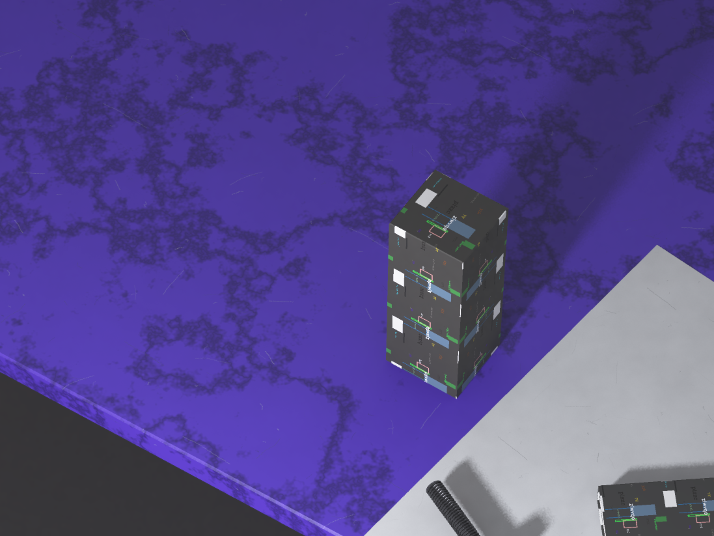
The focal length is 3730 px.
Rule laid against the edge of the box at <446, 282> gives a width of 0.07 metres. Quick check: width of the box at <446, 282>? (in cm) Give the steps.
Physical size = 7.0 cm (your figure)
So the width is 7.0 cm.
